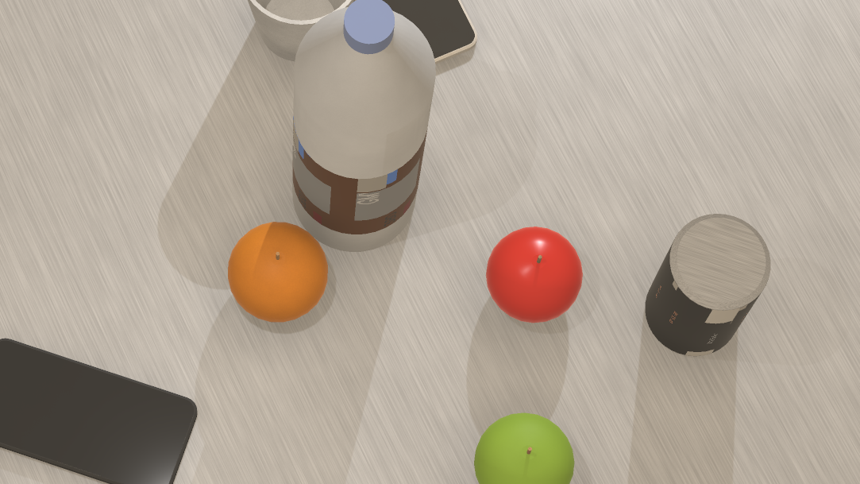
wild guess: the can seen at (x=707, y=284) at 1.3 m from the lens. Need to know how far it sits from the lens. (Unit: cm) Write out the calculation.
Real size ≈ 6.4 cm
Edge pixels: (665, 258), (748, 311)
Apparent size = √((748 − 665)² + (311 − 258)²) = 98 px
Focal length ≈ 2400 px
Depth = focal length × real size / apparent size = 2400 × 6.4 / 98 = 156.7 cm
